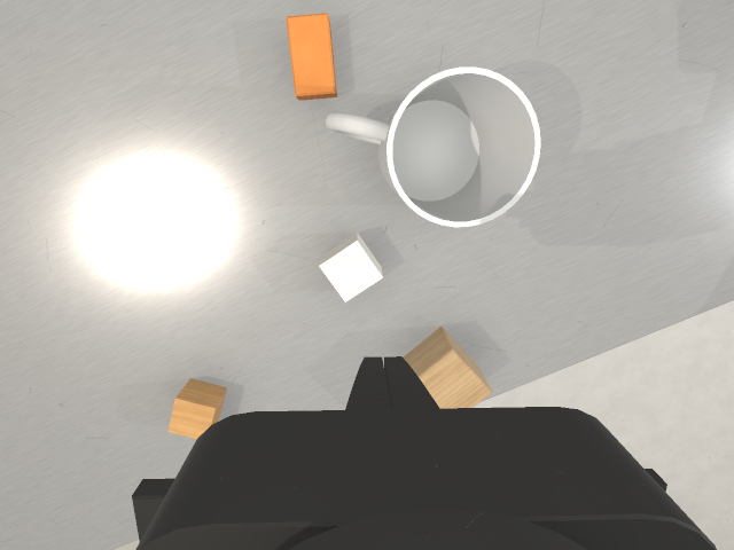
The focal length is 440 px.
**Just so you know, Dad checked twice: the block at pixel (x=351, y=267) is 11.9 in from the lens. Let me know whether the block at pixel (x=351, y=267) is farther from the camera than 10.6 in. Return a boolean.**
true

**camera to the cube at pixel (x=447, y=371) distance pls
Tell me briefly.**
It's 12.2 in away.

